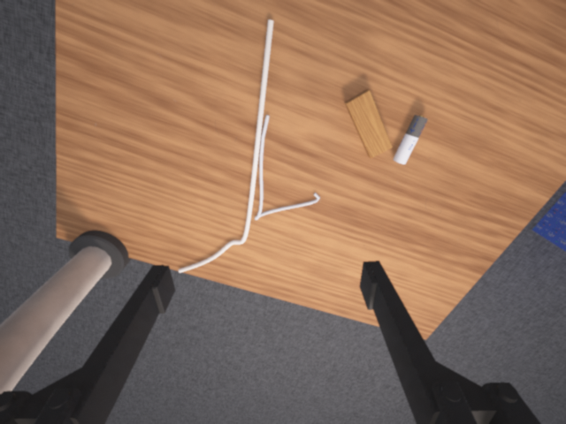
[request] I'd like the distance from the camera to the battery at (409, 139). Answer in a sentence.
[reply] That's 38 cm.
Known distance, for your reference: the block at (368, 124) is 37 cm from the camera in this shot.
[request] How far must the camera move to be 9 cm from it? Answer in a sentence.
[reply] Going by the figure you gave, it's 28 cm.
